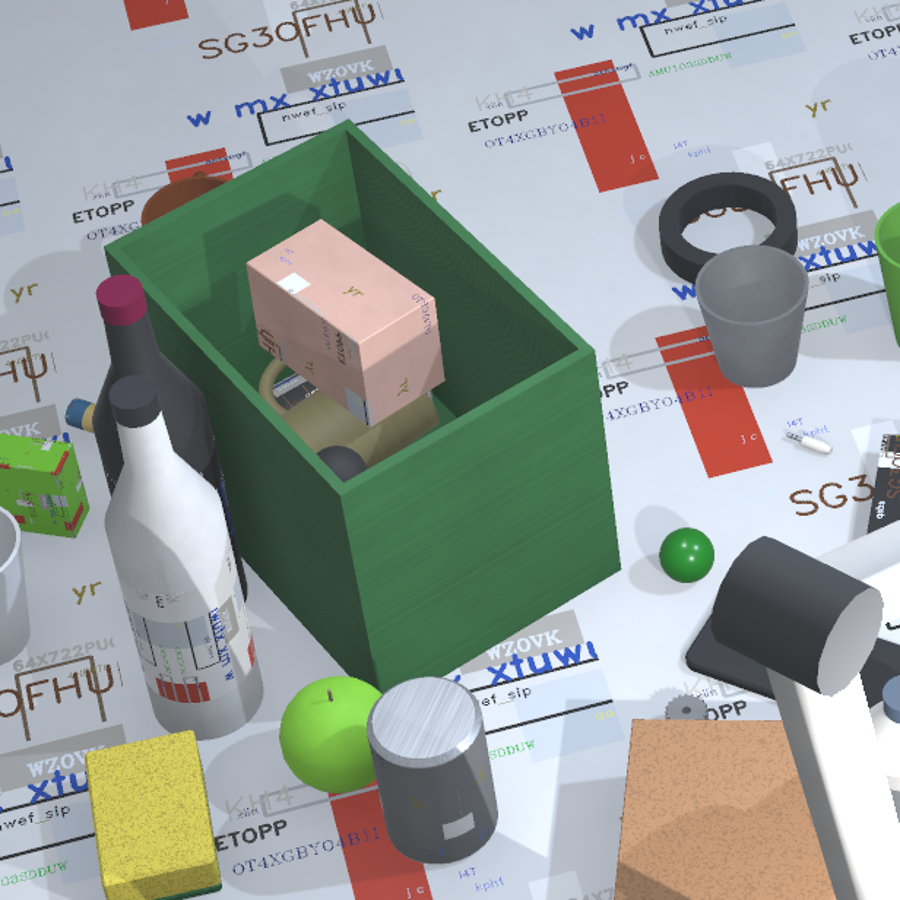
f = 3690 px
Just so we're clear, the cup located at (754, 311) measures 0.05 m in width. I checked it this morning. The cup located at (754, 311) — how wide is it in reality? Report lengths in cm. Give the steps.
Real size ≈ 5.0 cm, as given
Answer: 5.0 cm
